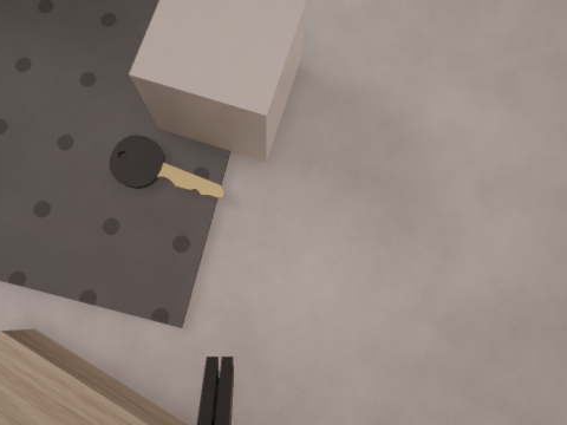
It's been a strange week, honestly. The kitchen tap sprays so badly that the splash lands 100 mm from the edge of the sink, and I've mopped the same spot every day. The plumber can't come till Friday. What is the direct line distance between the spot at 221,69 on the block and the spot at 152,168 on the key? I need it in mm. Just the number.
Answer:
66
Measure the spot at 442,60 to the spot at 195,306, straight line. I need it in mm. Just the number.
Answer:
169
